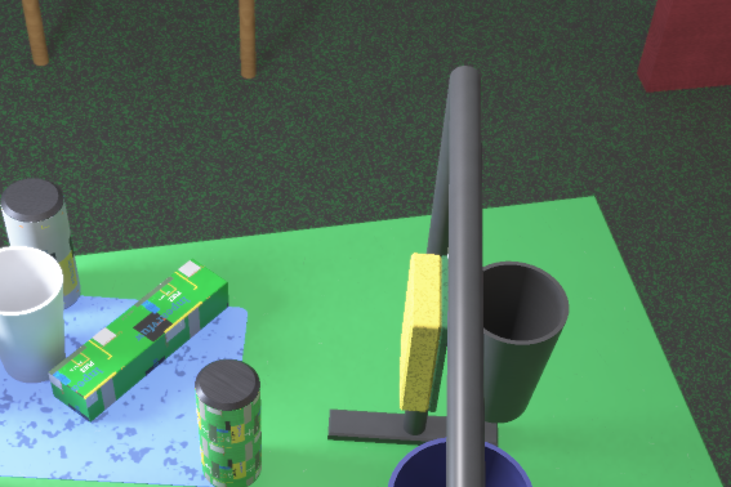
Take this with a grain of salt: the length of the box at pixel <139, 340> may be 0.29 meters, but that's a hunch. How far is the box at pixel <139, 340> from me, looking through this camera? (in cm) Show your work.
Real size ≈ 18.9 cm
Endpoints: (63, 402), (216, 274)
Apparent size = √((216 - 63)² + (402 - 274)²) = 199 px
Focal length ≈ 1310 px
Distance from the camera = focal length × real size / apparent size = 1310 × 18.9 / 199 = 124.4 cm
